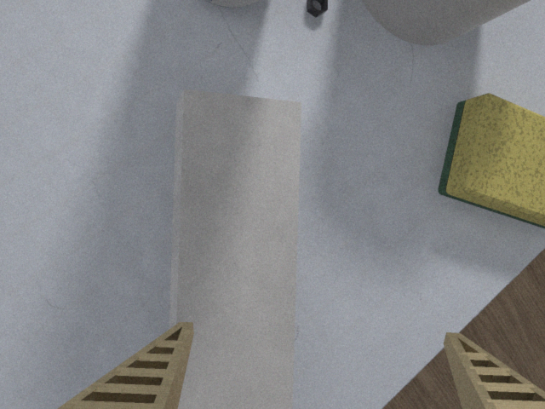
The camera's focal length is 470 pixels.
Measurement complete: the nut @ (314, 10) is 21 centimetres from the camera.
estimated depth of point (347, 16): 22 centimetres
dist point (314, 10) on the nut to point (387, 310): 15 centimetres
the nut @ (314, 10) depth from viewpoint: 21 centimetres
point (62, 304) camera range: 18 centimetres
